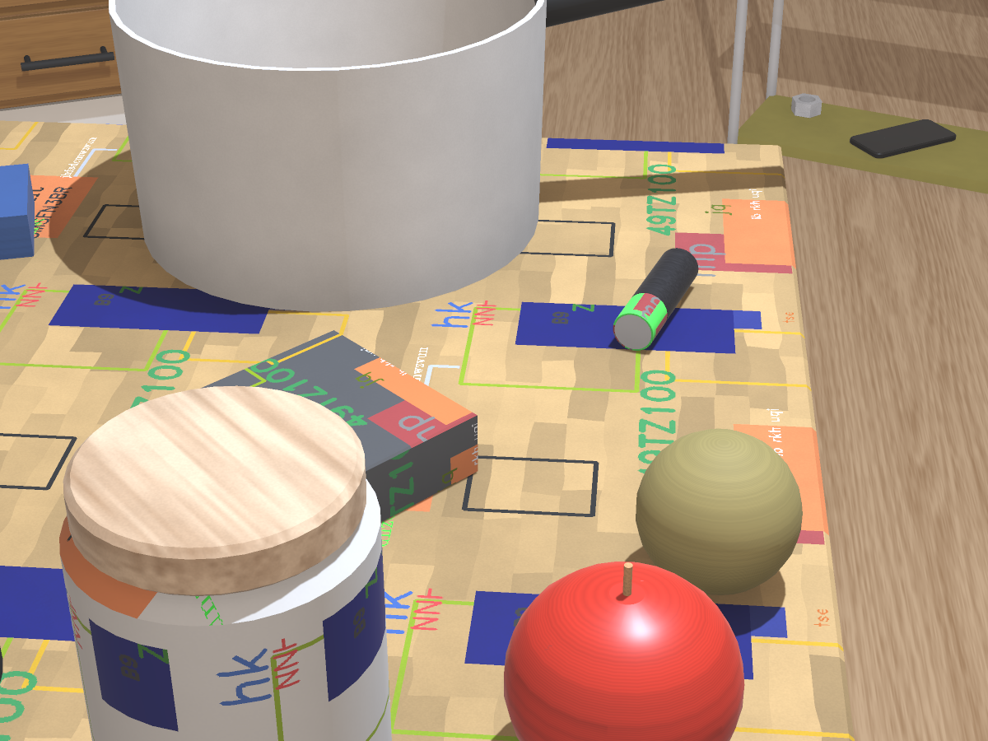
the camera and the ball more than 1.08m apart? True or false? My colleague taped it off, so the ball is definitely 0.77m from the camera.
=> False
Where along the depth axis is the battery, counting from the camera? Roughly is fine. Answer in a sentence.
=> Measured from the camera, the battery is 1.01m away.
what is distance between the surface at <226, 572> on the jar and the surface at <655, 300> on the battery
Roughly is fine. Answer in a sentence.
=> The direct distance between the surface at <226, 572> on the jar and the surface at <655, 300> on the battery works out to 0.49m.
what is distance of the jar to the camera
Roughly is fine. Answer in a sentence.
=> The depth of the jar is 0.58m.
